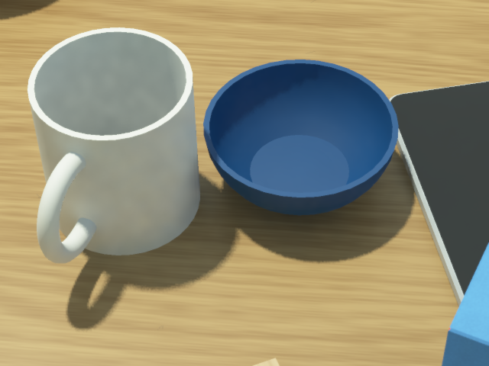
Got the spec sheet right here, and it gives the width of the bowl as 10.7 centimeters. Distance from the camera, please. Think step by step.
Actual span: about 10.7 cm (your figure)
Opposite edges: (205, 137), (397, 137)
Span in pixels = 397 - 205 = 192 px
Focal length: about 1220 px
Depth = focal length * actual span / span in pixels = 1220 * 10.7 / 192 = 68.0 cm
